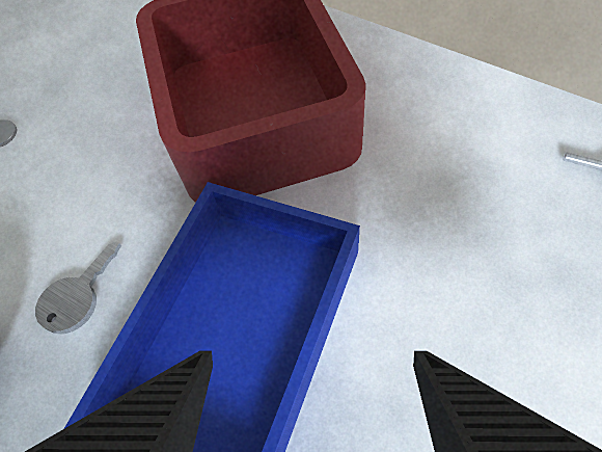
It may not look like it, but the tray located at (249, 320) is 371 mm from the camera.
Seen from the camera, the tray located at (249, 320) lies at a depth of 371 mm.
